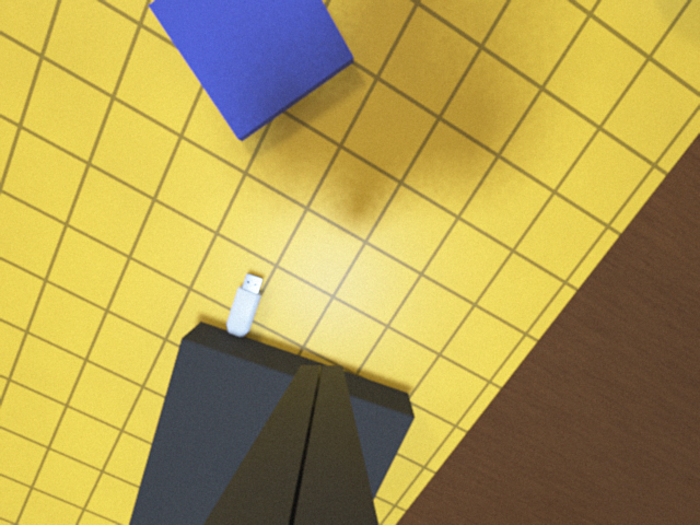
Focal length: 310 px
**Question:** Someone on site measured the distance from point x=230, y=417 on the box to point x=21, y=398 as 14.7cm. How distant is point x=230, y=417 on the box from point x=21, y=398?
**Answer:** 14.7cm

